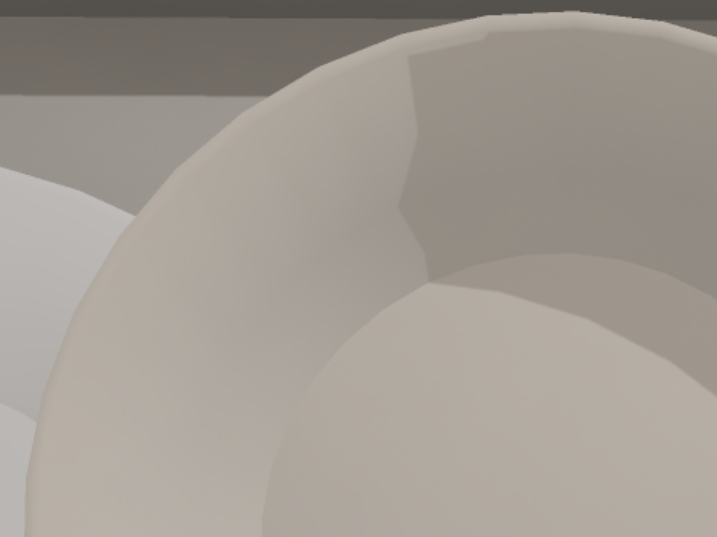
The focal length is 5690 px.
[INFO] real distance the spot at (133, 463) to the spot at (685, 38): 127 mm.
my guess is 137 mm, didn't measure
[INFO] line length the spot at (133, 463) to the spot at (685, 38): 127 mm.
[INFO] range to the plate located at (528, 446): 1041 mm.
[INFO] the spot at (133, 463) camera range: 1040 mm.
